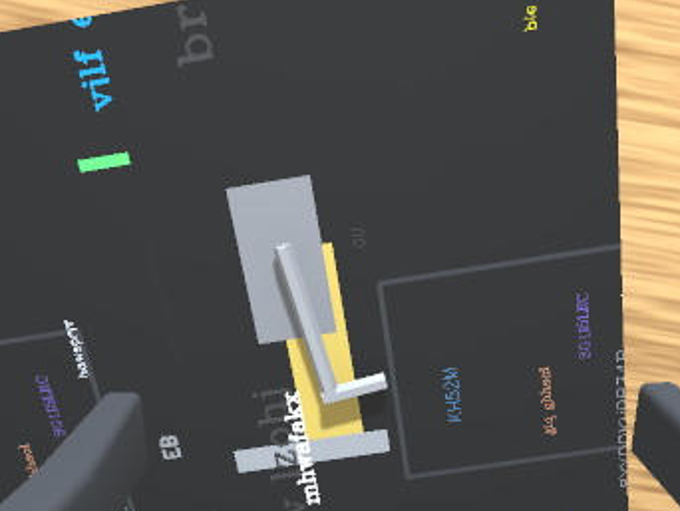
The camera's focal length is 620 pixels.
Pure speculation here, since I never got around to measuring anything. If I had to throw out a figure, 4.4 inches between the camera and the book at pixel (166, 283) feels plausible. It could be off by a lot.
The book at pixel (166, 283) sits 6.5 inches from the camera.
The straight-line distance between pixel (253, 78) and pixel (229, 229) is 1.5 inches.
